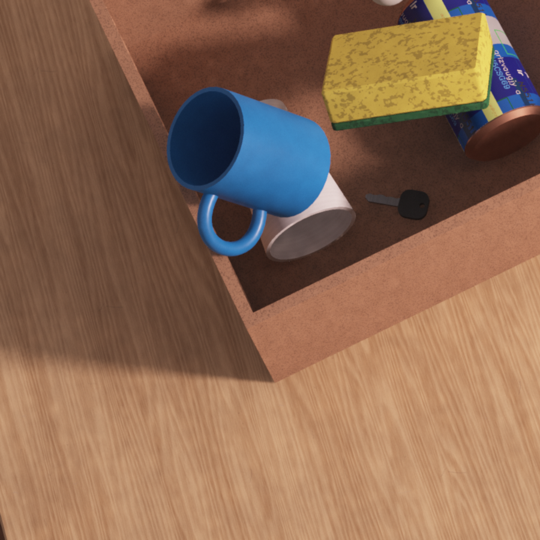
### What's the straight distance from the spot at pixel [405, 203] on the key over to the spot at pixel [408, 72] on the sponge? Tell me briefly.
approx 0.13m

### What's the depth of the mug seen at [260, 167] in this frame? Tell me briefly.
Maybe 1.8m.

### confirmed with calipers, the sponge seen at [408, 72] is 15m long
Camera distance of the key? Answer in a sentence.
The camera is 1.95m from the key.

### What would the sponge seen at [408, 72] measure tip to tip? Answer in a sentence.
15m can't be right. It looks like about 0.12m.

